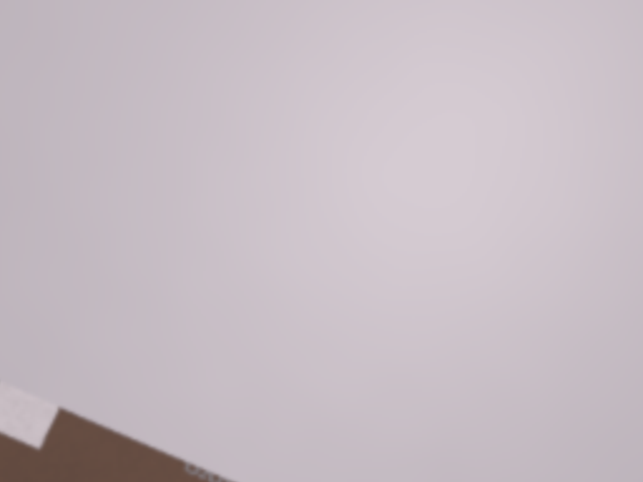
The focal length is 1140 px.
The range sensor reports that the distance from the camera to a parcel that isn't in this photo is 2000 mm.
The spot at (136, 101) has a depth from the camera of 174 mm.
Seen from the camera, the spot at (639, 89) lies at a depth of 191 mm.
